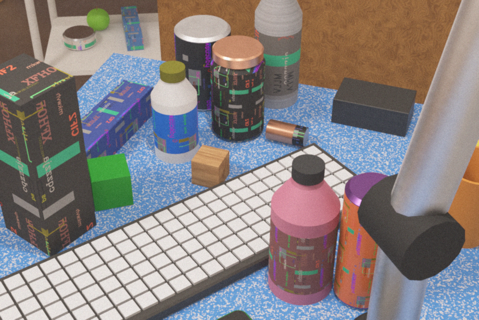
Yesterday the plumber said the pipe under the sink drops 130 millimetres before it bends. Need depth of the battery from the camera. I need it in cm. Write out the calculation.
True size ≈ 2.5 cm
Endpoints: (284, 143), (289, 123)
Size in pixels = √((289 - 284)² + (143 - 123)²) = 21 px
Focal length ≈ 750 px
Depth = focal length · true size / size in pixels = 750 · 2.5 / 21 = 89.3 cm
